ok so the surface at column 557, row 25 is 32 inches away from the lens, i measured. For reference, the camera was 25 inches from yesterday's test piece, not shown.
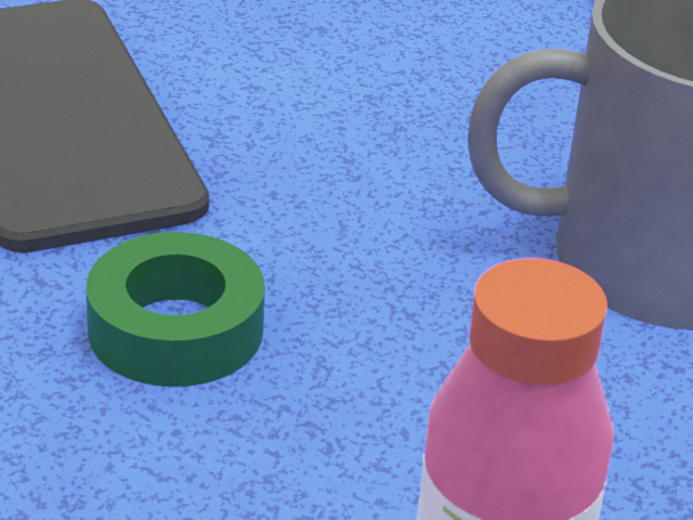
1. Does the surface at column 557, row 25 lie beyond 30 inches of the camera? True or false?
True
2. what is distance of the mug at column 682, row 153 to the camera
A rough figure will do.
23 inches
